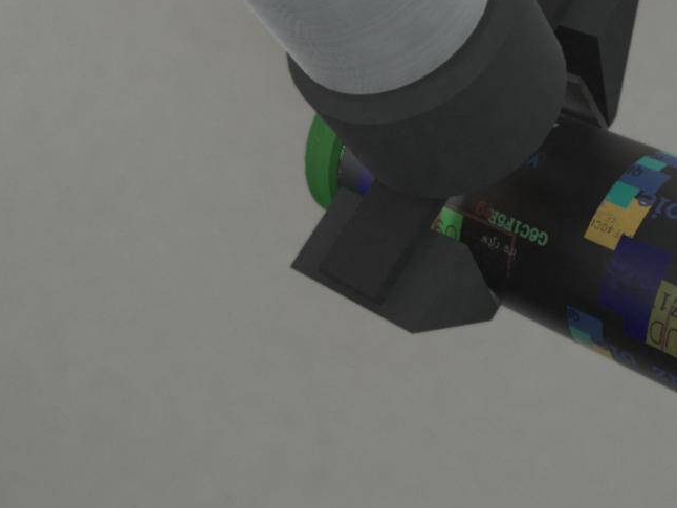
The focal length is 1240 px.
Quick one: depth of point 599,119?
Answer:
38.6cm.
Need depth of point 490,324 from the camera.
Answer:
157.5cm.
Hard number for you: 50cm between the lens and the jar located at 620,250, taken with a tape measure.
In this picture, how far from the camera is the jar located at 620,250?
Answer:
50cm.
